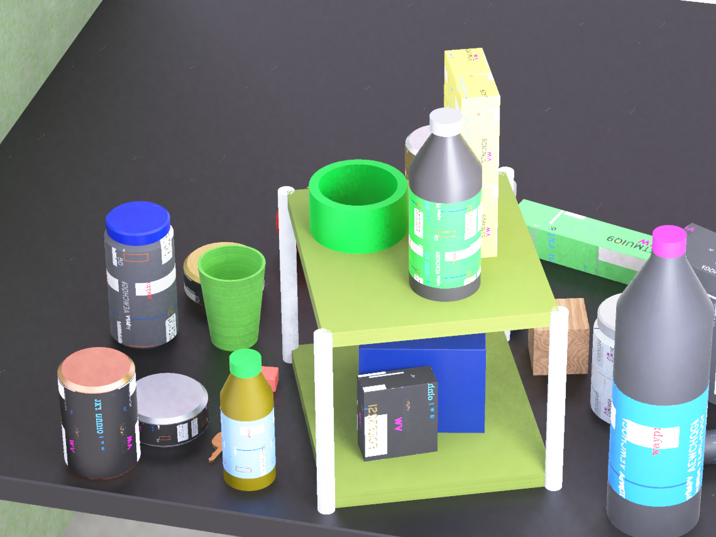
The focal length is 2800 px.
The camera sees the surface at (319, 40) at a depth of 3.44 meters.
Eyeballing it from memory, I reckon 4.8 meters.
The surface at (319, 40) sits 3.44 meters from the camera.
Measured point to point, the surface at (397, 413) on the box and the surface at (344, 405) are 0.11 meters apart.
